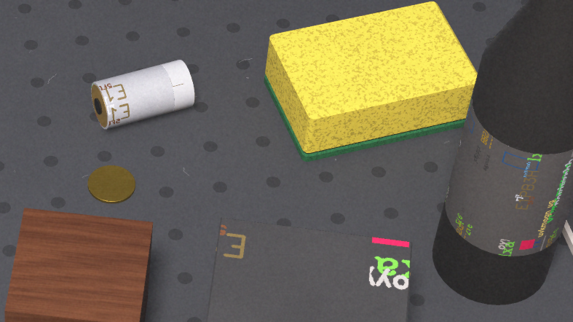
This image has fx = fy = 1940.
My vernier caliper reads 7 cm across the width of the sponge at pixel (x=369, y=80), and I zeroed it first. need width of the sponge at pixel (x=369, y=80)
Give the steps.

Actual span = 7.0 cm (from the question)
No estimate is needed, so the answer is 7.0 cm.
